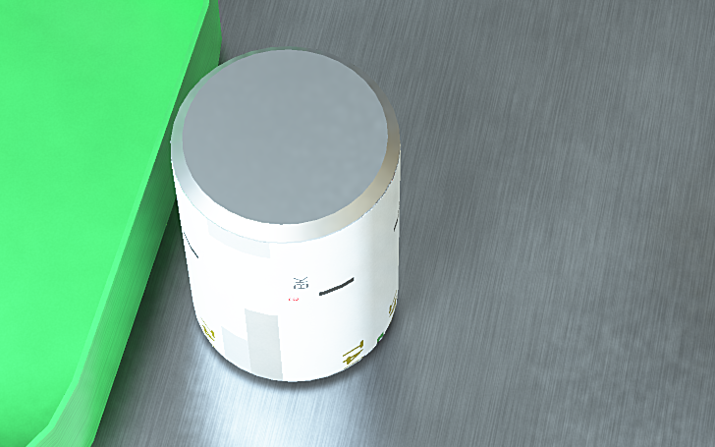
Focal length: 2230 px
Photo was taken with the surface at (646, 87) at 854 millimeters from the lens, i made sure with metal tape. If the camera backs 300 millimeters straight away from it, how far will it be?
1154 millimeters

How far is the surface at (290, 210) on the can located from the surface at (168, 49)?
178 millimeters

